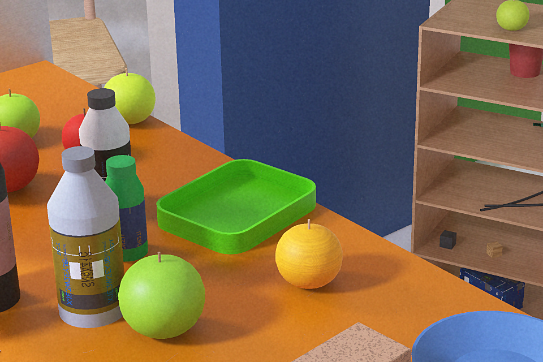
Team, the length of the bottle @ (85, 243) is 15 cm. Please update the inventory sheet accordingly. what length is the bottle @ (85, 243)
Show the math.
Actual size ≈ 15.0 cm (as stated)
Answer: 15.0 cm
